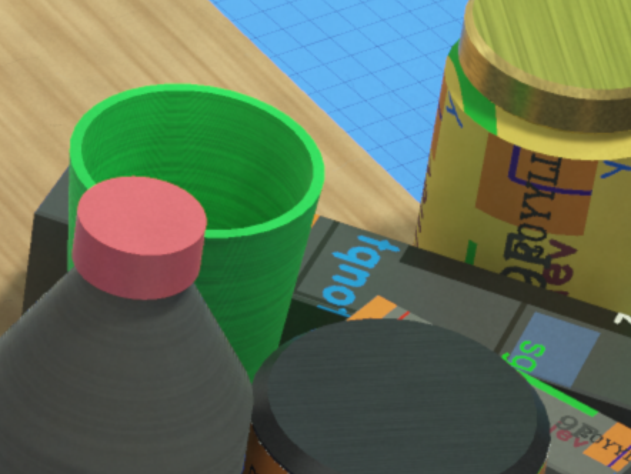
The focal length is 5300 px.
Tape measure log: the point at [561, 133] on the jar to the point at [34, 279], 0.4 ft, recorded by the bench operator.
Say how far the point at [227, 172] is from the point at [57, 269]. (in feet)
0.2 ft
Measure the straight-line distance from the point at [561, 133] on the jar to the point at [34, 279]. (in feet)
0.4 ft
